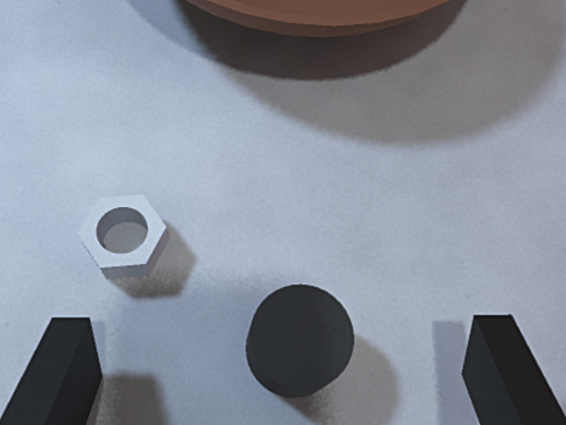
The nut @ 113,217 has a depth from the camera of 15.4 cm.
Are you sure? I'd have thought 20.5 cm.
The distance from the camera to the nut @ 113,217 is 15.4 cm.
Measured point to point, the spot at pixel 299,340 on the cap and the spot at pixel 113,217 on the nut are 6 cm apart.
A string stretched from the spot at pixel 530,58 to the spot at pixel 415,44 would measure 4.1 cm.
